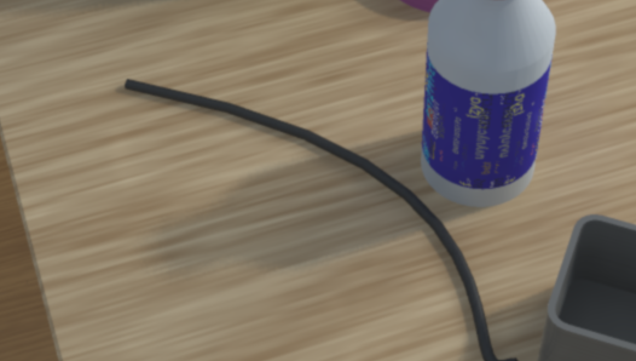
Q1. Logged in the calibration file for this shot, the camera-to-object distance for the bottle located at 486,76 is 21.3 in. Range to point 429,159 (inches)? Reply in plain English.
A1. The z-distance from the camera to point 429,159 is 23.7 in.

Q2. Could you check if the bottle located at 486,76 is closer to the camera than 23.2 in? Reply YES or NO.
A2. YES

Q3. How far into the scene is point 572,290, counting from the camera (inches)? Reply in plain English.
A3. In camera coordinates, point 572,290 has a depth of 22.6 in.

